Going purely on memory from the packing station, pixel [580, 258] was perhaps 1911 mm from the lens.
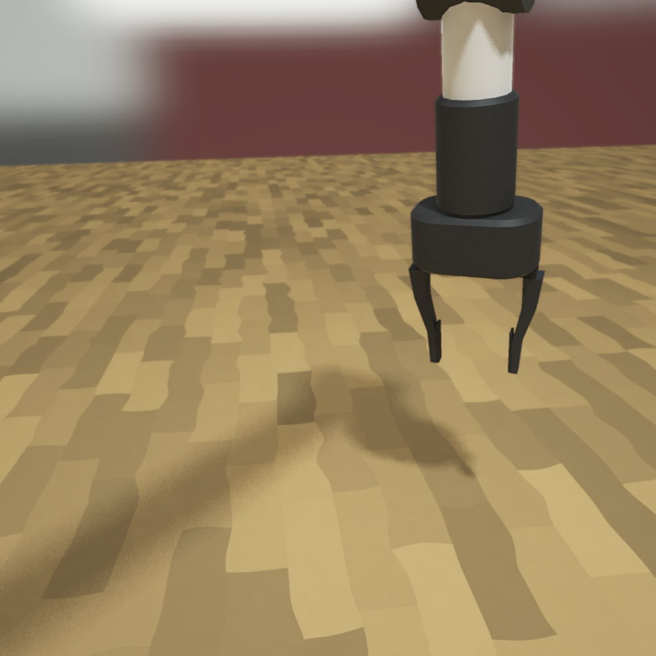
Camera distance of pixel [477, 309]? Pixel [477, 309] sits about 1076 mm away.
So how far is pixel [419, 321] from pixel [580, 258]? The distance is about 579 mm.
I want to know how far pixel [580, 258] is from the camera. 1405 mm or so.
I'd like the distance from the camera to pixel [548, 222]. Pixel [548, 222] sits about 1820 mm away.
